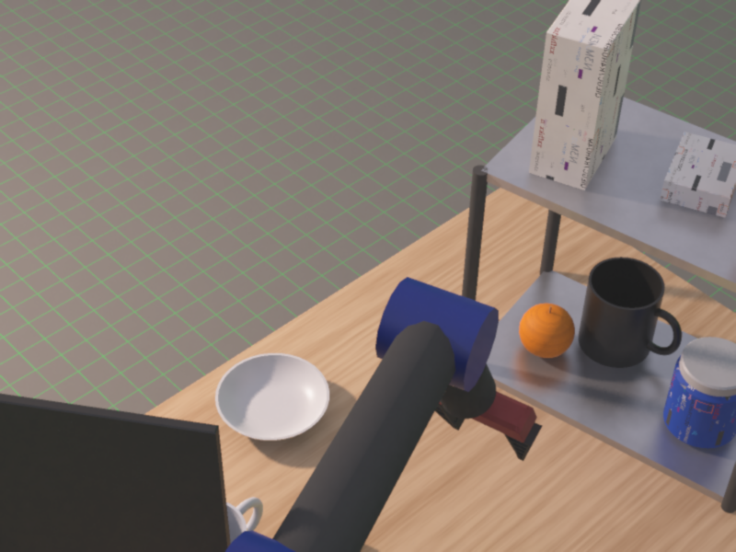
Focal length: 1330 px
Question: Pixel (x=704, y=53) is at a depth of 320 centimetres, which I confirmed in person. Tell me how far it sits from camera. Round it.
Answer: 320 centimetres

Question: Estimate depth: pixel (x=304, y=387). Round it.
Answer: 157 centimetres

